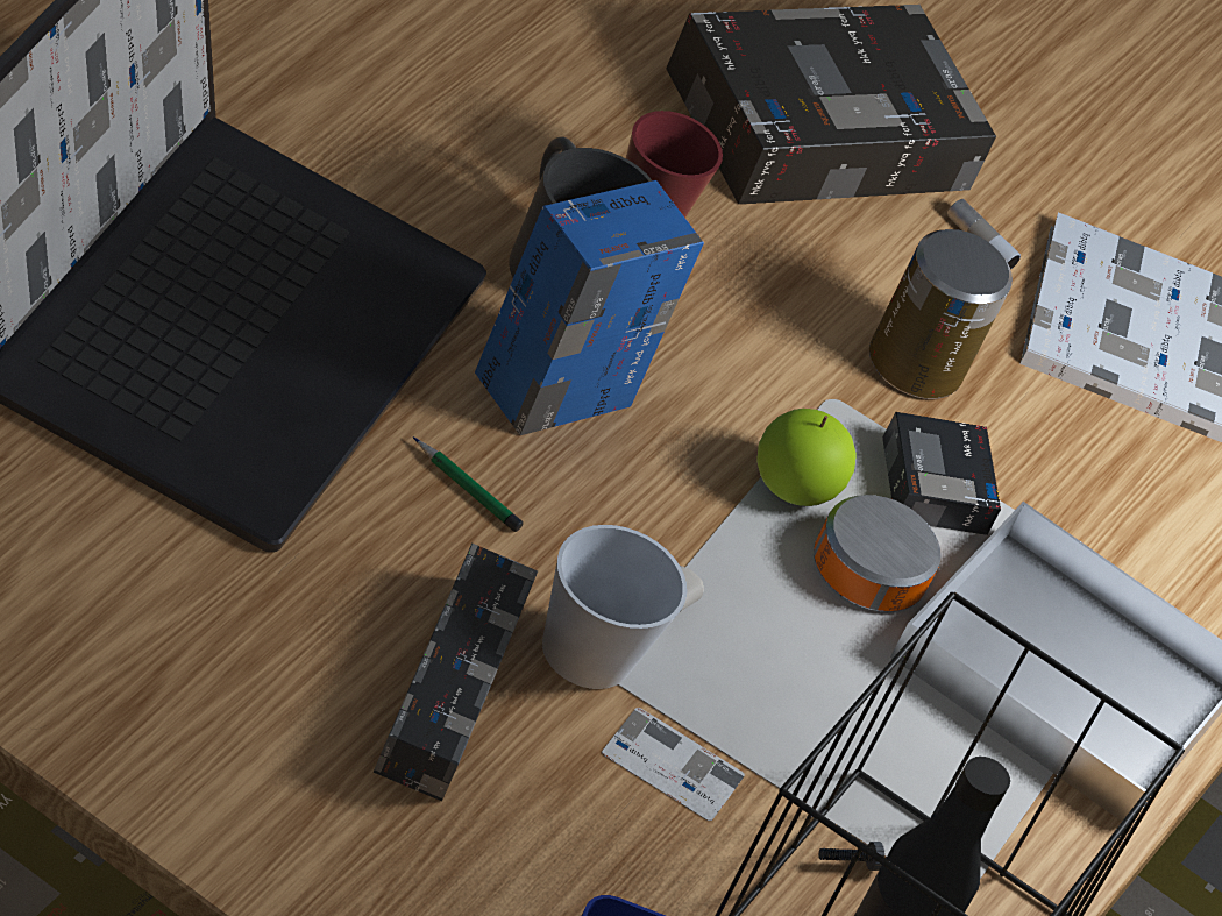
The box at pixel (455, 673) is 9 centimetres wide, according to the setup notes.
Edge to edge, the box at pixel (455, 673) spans 9 centimetres.
